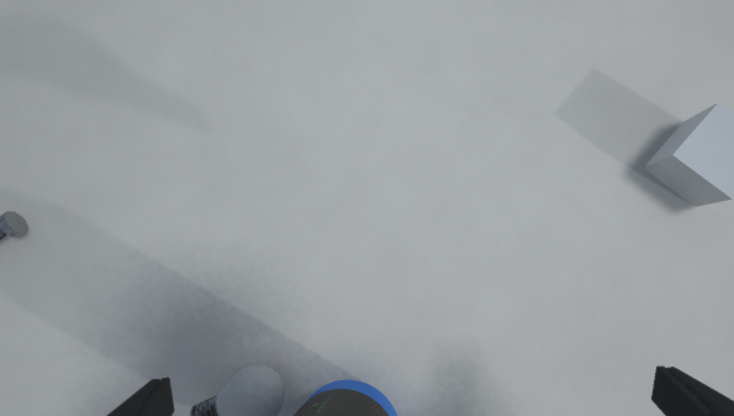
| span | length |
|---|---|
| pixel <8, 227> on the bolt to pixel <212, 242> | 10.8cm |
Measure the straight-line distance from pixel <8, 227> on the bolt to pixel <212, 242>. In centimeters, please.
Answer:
10.8
